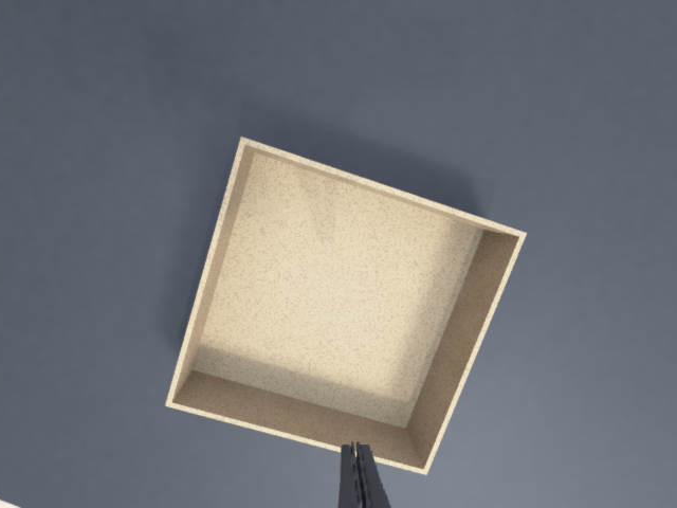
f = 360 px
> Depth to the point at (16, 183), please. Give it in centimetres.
17.3 centimeters
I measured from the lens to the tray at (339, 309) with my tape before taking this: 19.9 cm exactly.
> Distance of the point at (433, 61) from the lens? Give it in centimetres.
18.6 centimeters
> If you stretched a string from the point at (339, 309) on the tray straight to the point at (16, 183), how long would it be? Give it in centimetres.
18 centimeters
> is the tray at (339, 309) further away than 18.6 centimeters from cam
yes
